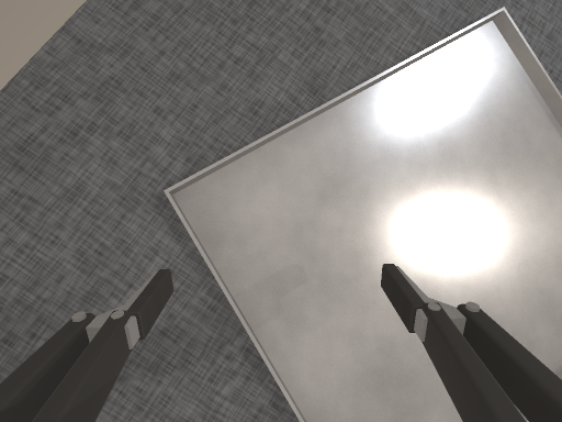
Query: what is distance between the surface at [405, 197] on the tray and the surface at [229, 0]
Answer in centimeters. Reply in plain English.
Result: 19.1 cm or so.
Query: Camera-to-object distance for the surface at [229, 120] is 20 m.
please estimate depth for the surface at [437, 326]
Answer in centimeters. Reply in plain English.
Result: Approximately 10.4 cm.
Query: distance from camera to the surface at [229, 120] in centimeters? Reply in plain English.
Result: 20 m can't be right. It looks like about 20.2 cm.
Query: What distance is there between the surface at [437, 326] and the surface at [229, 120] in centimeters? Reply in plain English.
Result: Close to 17 cm.
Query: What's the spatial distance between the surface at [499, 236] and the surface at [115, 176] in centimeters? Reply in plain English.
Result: Just about 27.3 cm.
